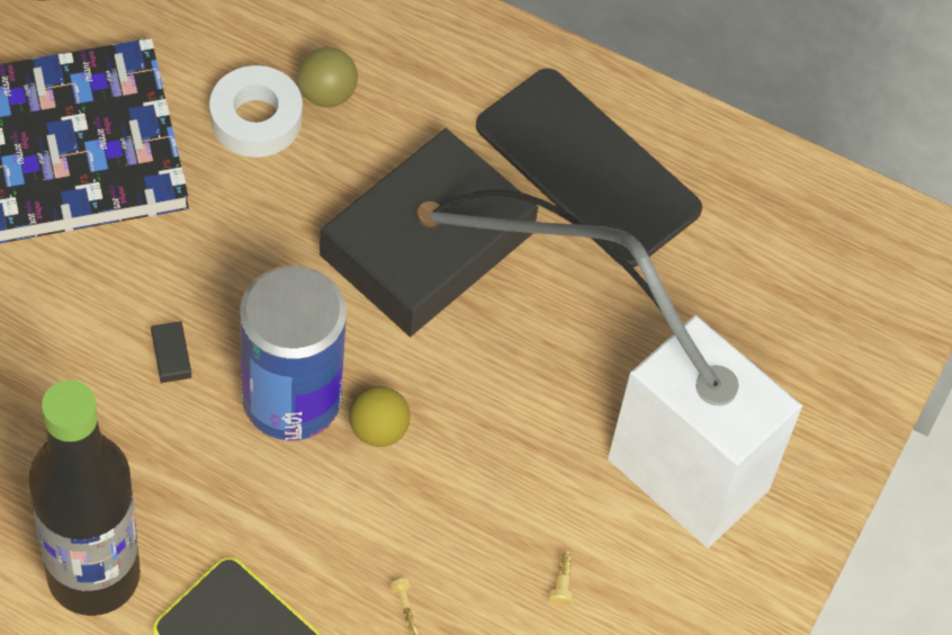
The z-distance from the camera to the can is 155cm.
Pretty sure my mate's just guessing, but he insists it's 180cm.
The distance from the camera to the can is 155cm.
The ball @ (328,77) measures 4cm across.
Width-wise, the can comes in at 6cm.
